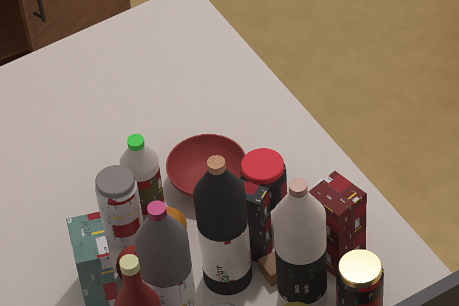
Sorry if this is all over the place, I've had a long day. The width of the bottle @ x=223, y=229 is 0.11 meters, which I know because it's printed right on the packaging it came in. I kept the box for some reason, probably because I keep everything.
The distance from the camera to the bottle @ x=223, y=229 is 3.27 meters.
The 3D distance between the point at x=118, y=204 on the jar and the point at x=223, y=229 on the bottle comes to 0.3 meters.
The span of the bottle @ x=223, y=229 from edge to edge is 0.11 meters.
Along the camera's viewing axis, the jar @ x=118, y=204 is 3.43 meters out.
